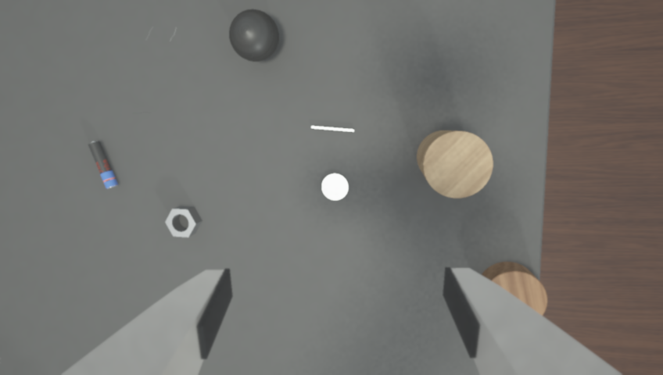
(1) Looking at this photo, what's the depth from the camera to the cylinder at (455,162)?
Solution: About 10.4 inches.
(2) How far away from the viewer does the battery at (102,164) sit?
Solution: About 15 inches.
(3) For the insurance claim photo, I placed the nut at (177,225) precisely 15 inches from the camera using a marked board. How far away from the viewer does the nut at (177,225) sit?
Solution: 15 inches.
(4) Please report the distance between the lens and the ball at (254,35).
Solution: About 12.4 inches.
